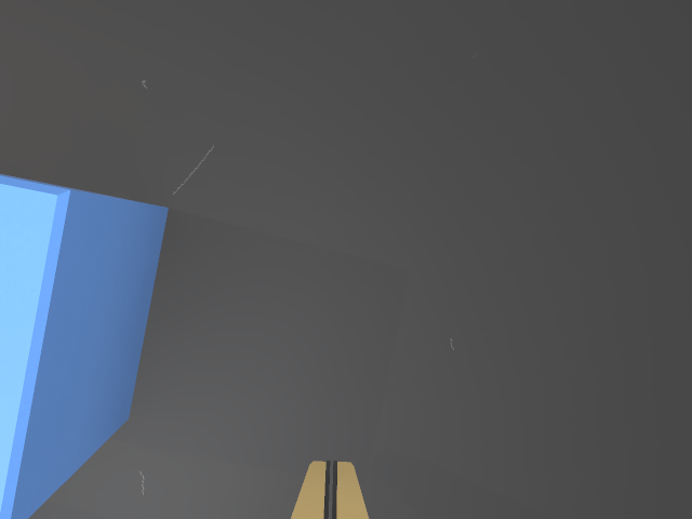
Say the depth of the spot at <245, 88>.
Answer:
About 13.8 centimetres.
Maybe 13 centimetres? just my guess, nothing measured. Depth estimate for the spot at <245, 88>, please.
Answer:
It's 13.8 centimetres away.
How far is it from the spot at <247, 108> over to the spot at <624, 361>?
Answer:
Roughly 12.8 centimetres.
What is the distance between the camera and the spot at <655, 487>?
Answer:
15.1 centimetres or so.
